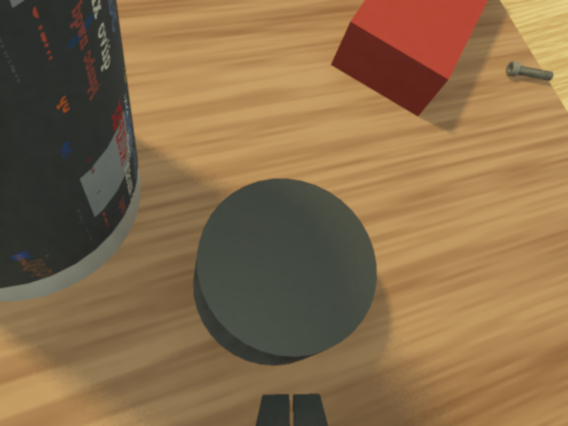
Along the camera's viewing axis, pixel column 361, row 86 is 187 mm out.
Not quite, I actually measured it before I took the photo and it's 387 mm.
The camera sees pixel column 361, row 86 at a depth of 387 mm.
